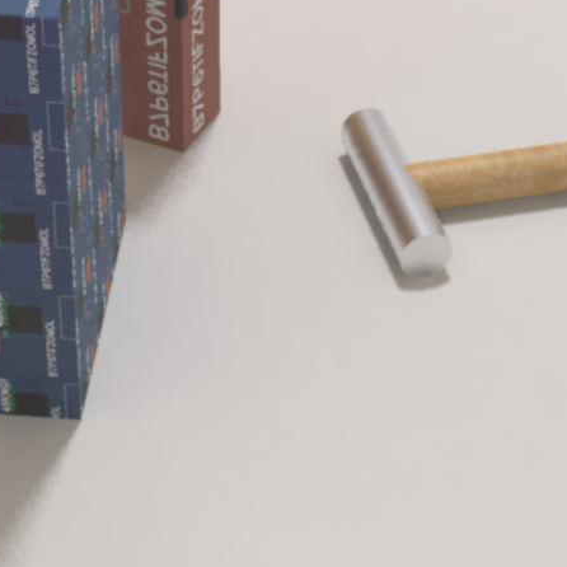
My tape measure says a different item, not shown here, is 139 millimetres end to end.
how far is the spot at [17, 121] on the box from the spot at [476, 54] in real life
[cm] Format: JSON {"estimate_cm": 41.1}
